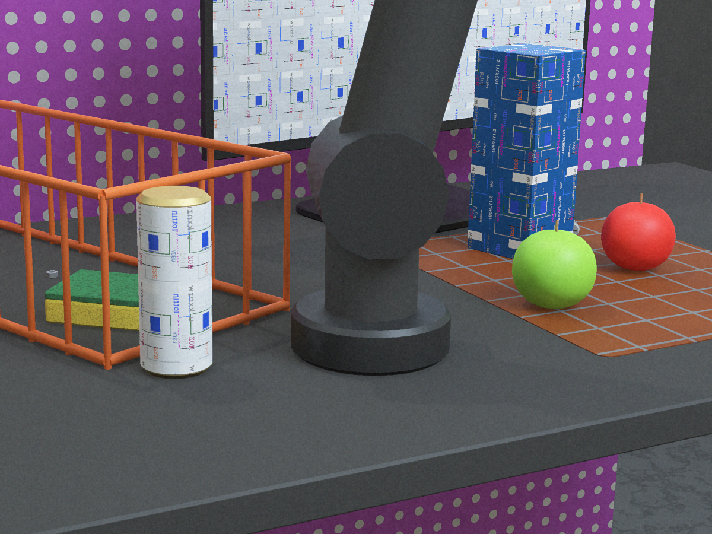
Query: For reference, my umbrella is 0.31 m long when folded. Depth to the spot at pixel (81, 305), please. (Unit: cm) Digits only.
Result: 107.2
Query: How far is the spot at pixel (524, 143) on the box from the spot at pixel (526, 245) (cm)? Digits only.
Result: 16.7
